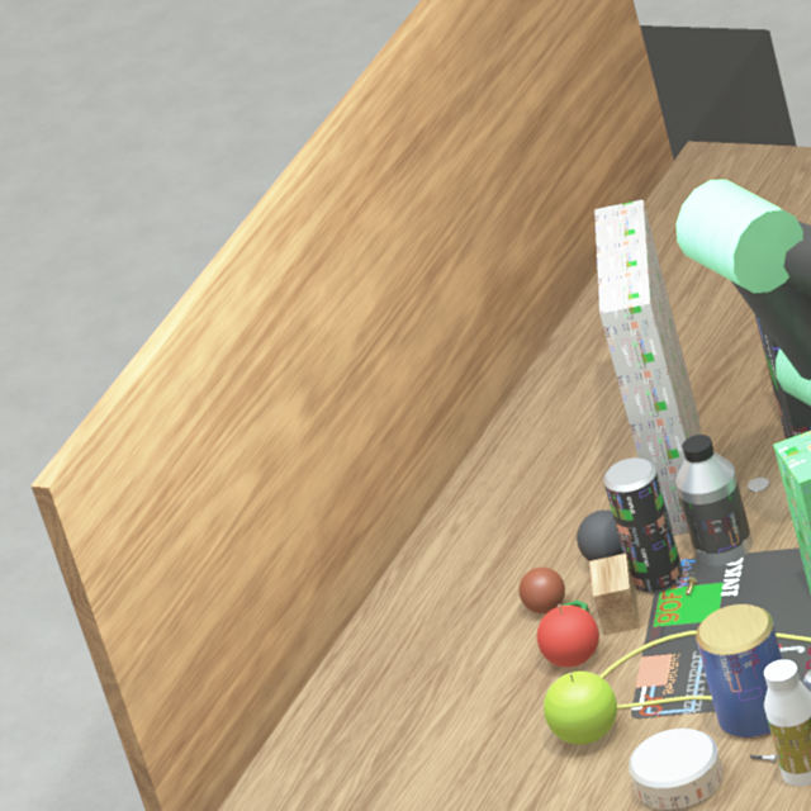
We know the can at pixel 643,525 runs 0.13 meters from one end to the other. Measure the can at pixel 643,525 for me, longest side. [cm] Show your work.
Real size ≈ 13.0 cm (from the question)
So the length is 13.0 cm.
